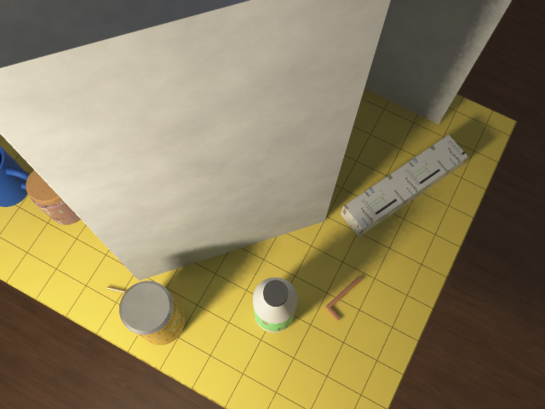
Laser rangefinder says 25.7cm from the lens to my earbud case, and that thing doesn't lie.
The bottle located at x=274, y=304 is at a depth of 70.7cm.
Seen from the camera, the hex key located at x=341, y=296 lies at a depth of 85.1cm.
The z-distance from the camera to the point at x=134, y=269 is 80.5cm.
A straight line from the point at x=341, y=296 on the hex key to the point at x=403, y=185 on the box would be 18.6cm long.
